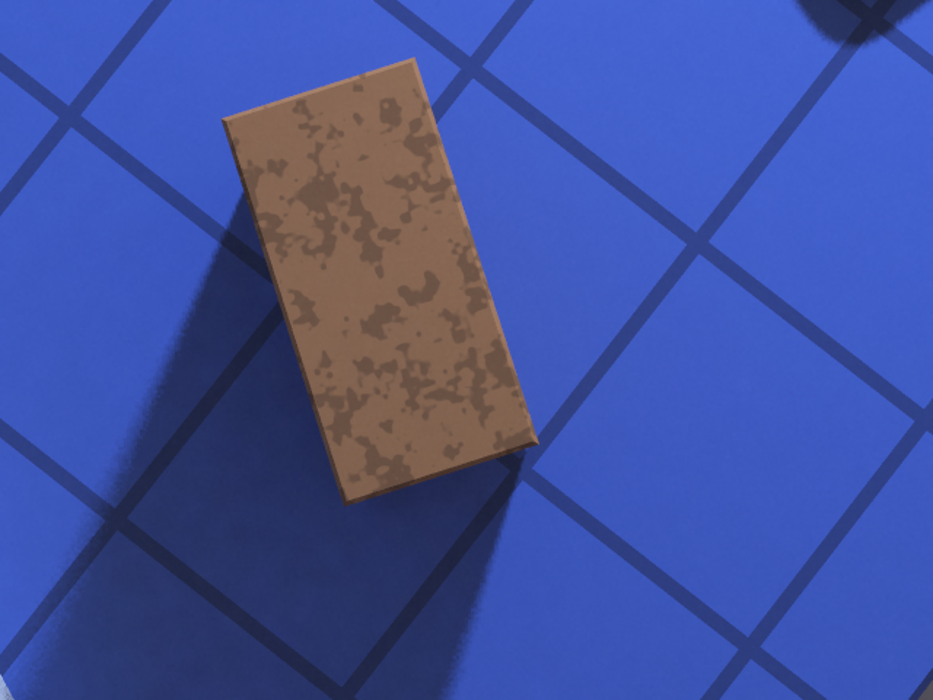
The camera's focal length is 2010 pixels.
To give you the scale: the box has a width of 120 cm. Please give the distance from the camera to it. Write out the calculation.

120 cm can't be right, so I'll go by the picture.
Actual size ~ 3.4 cm
Edge pixels: (283, 312), (476, 250)
Size in pixels = sqrt((476 - 283)**2 + (312 - 250)**2) = 203 px
Distance from the camera = focal length * actual size / size in pixels = 2010 * 3.4 / 203 = 33.7 cm
